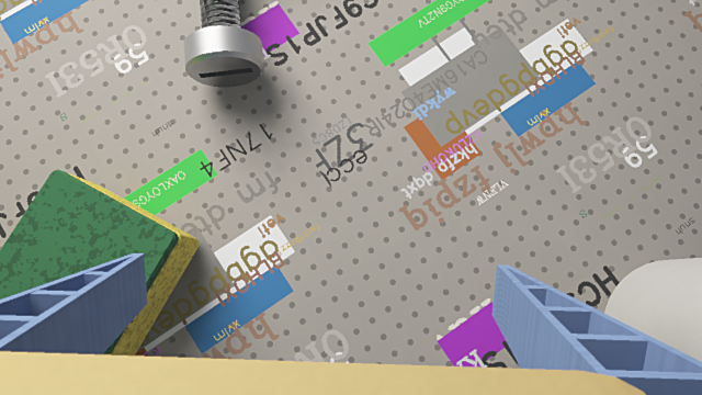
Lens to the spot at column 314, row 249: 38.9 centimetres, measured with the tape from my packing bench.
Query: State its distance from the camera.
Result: 38.9 centimetres
